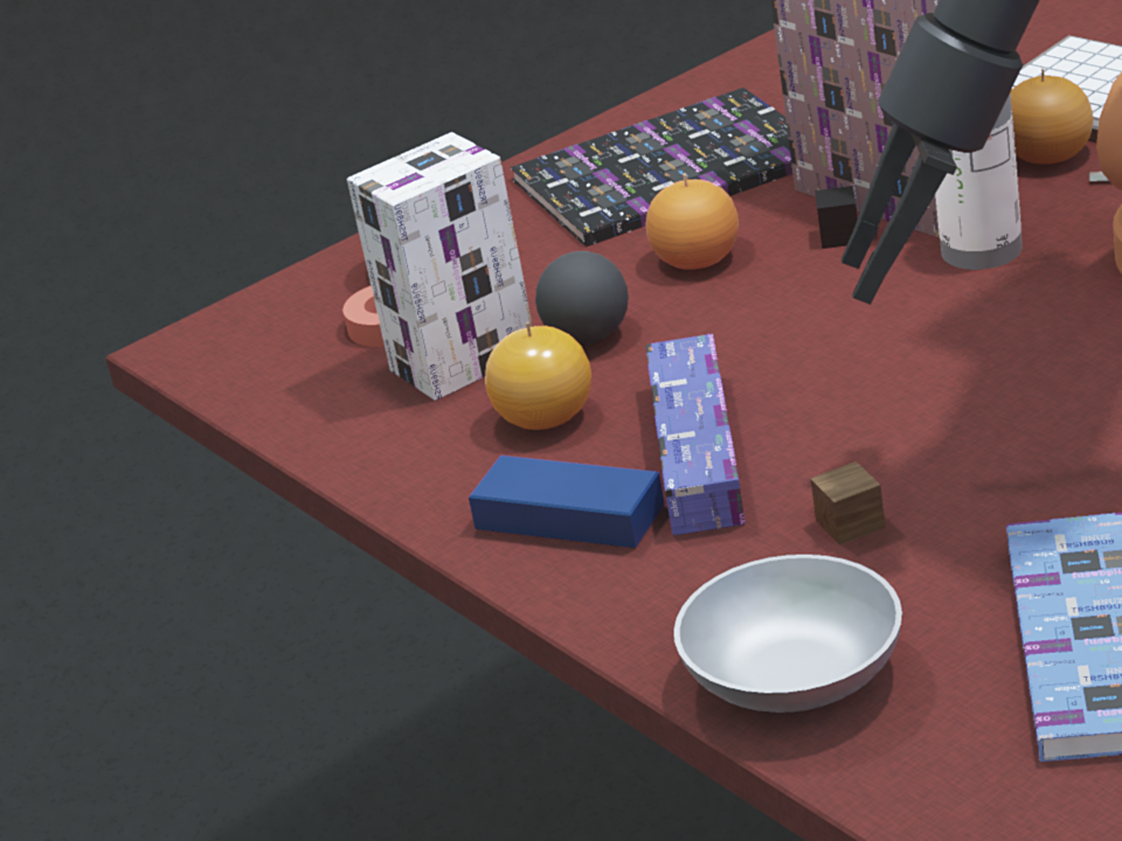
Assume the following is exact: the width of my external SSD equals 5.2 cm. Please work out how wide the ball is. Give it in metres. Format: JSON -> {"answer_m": 0.06}
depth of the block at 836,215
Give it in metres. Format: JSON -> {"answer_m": 1.93}
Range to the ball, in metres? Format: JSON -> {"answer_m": 1.83}
